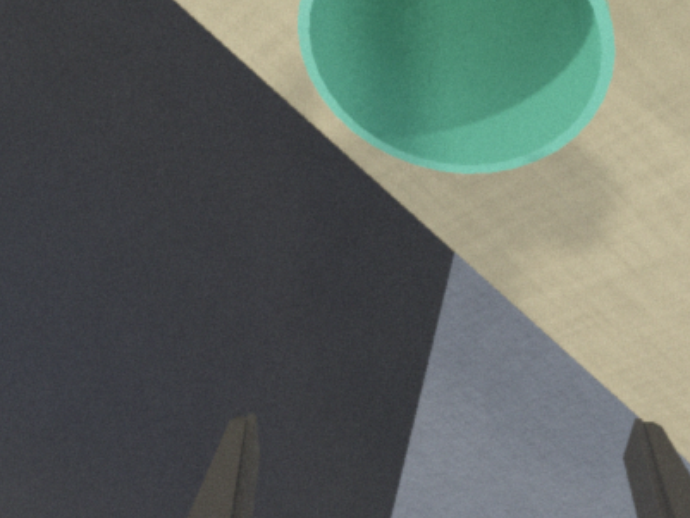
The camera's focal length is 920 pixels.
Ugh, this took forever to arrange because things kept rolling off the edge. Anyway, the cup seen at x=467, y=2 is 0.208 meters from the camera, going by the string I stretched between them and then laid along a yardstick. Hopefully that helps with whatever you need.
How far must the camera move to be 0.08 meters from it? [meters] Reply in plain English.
Going by the figure you gave, it's 0.128 meters.
